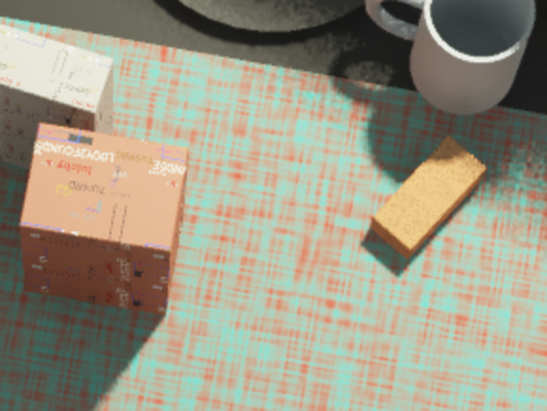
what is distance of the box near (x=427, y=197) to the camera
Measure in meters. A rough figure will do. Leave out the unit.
2.3
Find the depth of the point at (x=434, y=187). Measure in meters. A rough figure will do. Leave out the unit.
2.3
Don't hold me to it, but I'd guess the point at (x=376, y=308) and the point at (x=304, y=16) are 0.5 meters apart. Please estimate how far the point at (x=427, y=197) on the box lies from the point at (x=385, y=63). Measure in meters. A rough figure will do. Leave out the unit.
0.1
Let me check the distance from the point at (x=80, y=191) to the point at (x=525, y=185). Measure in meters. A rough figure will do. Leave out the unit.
0.3
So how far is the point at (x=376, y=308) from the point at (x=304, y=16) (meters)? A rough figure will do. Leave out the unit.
0.2
